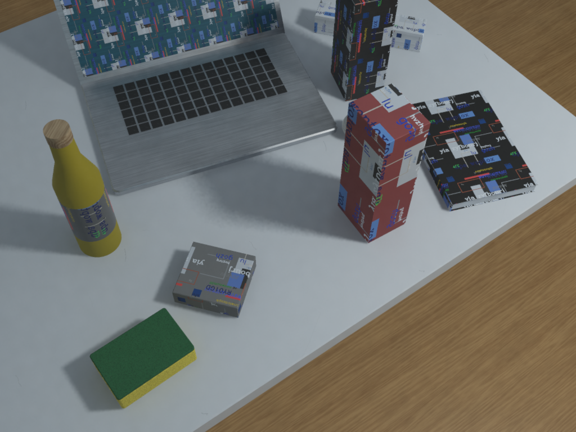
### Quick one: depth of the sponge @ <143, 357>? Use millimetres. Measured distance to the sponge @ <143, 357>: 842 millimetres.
842 millimetres

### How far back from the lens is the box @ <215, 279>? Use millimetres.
around 914 millimetres

